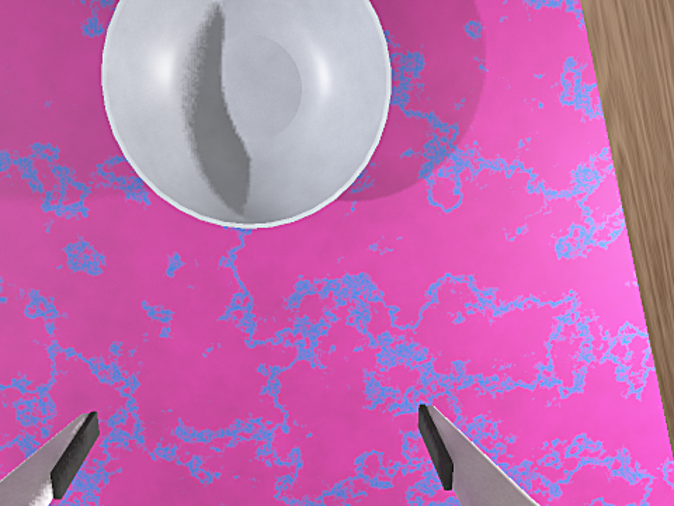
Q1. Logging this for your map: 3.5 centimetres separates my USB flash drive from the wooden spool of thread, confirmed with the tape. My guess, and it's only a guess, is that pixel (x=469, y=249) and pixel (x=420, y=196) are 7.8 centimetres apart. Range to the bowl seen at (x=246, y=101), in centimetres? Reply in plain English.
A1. About 38.7 centimetres from the camera.

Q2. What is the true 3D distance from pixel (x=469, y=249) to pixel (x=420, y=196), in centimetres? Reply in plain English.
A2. My estimate is 6.1 centimetres.

